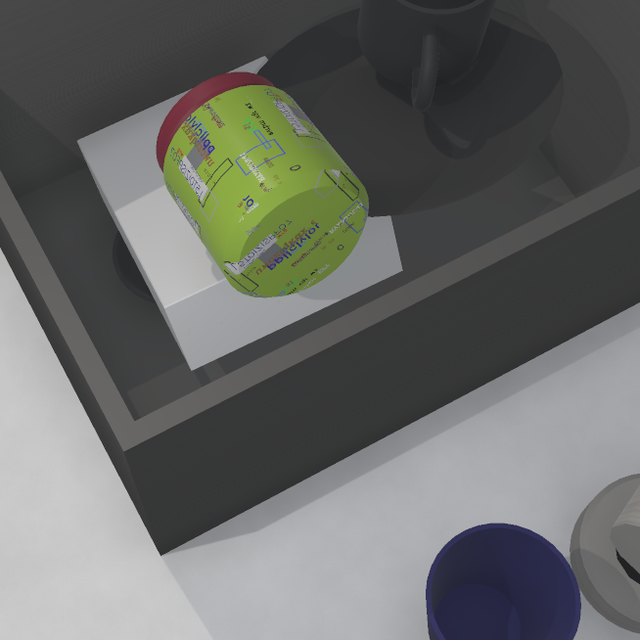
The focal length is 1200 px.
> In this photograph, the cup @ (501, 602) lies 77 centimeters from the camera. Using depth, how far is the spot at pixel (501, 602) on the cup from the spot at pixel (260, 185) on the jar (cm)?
Straight line: 33.1 centimeters.
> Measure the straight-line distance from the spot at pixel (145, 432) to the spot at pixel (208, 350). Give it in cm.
15.5 centimeters
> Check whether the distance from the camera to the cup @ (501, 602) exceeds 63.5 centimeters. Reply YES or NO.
YES
